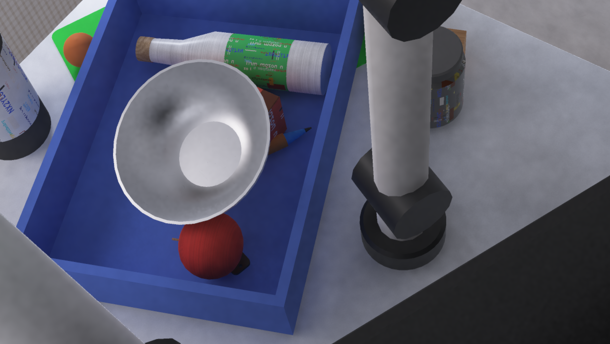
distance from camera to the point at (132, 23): 120 cm.
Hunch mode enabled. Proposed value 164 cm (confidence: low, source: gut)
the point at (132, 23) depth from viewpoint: 120 cm.
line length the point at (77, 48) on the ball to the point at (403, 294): 50 cm.
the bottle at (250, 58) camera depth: 109 cm.
